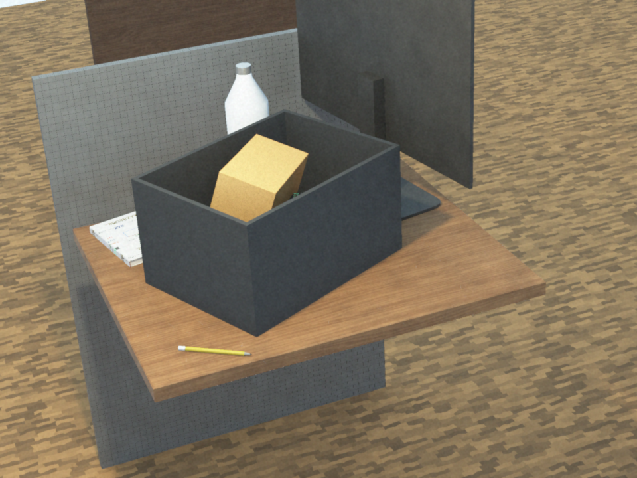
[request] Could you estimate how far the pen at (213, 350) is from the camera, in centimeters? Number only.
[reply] 204
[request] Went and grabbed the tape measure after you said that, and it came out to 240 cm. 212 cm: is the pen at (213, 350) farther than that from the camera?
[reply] Yes
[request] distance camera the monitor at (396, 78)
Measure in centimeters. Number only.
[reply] 274
